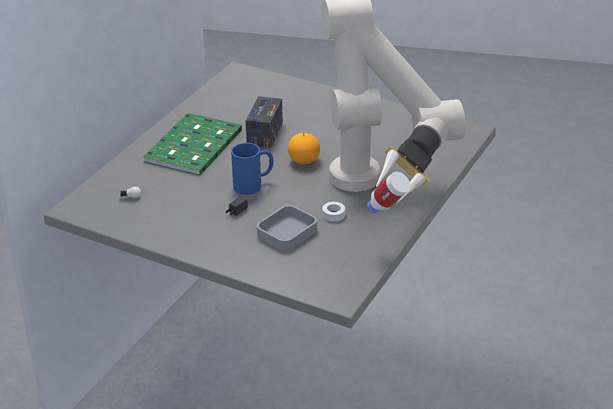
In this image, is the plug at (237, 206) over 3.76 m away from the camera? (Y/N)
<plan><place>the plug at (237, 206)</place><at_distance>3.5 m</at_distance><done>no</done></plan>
N
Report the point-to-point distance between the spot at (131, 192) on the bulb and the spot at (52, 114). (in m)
0.28
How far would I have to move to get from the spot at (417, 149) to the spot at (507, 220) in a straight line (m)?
1.44
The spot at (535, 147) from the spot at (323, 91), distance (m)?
1.43
